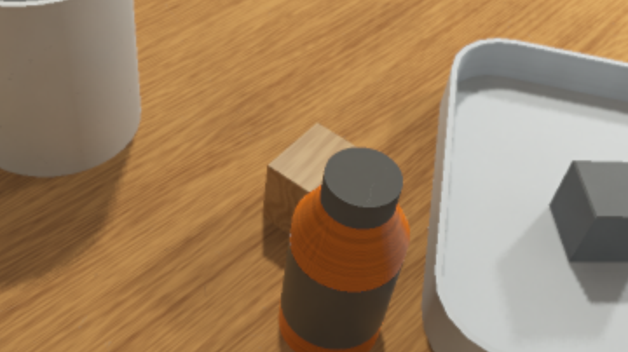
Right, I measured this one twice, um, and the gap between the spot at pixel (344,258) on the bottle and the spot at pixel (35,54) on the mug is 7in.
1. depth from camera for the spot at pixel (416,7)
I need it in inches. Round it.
23in
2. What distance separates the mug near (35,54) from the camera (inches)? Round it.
15in
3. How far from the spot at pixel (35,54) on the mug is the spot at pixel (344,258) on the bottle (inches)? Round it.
7in
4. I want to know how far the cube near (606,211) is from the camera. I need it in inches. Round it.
16in
